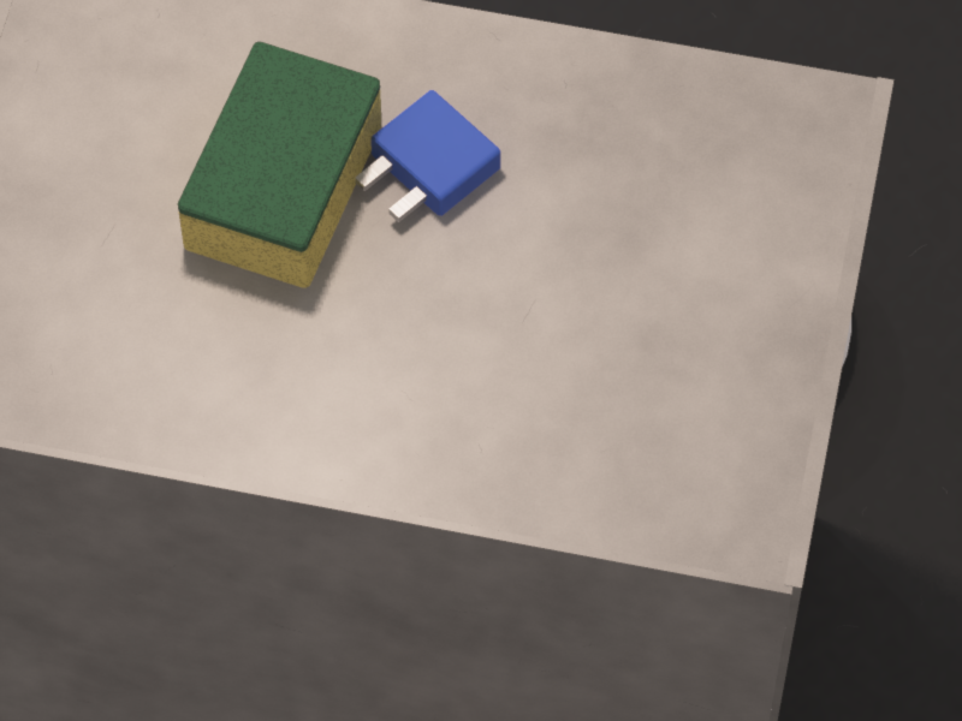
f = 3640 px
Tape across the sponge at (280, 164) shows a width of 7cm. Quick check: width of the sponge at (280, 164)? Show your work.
True size = 7.0 cm (from the question)
So the width is 7.0 cm.
